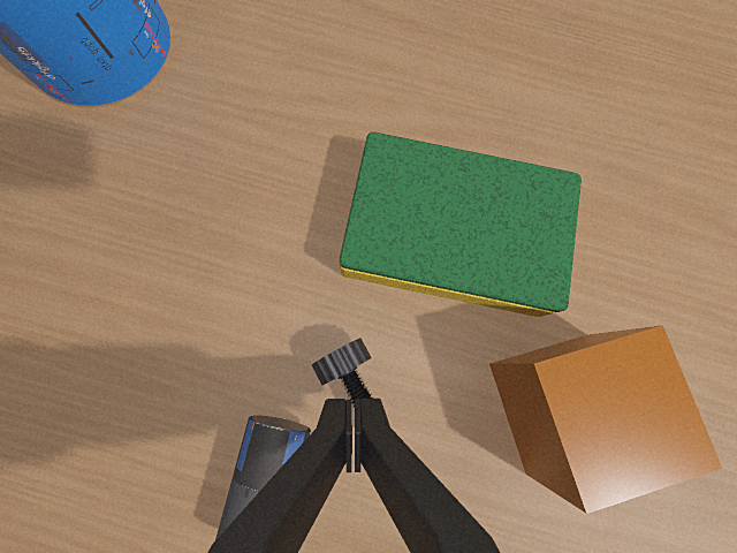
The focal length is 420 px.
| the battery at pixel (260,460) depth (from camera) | 15.7 centimetres |
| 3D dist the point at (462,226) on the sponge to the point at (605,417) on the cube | 8.8 centimetres |
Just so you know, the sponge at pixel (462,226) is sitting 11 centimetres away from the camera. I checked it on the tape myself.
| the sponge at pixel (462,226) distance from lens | 11 centimetres |
